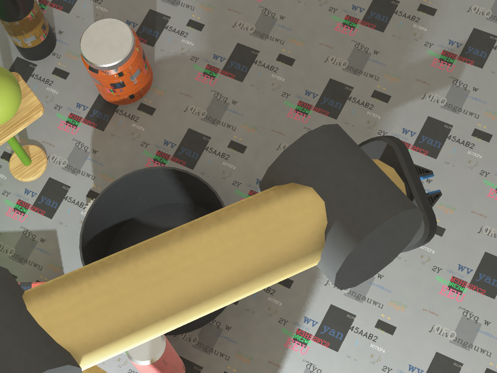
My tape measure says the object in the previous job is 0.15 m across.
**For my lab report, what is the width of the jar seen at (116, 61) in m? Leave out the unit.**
0.08

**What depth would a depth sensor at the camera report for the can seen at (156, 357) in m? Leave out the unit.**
1.68

